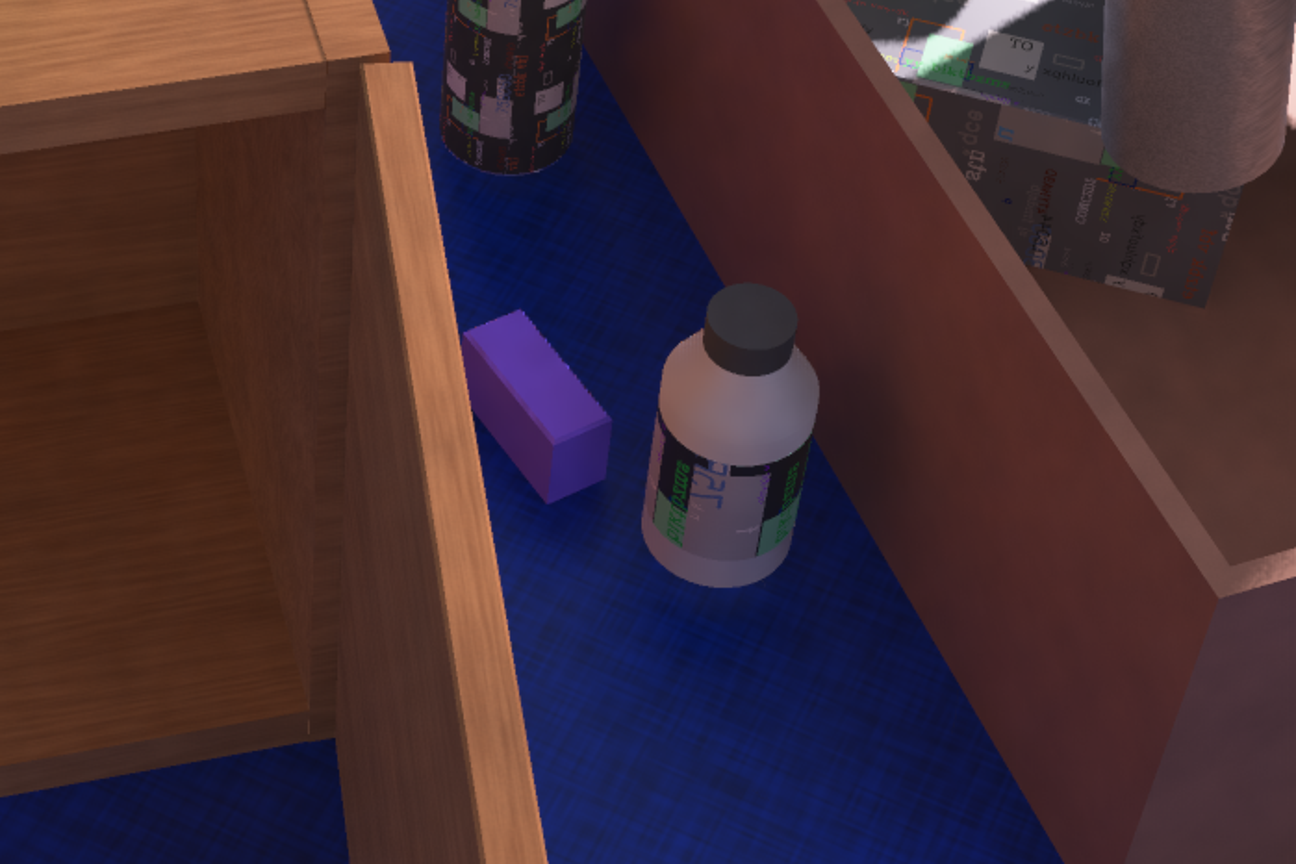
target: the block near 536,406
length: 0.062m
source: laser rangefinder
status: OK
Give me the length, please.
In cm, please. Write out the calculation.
Actual size = 6.2 cm (from the question)
Answer: 6.2 cm
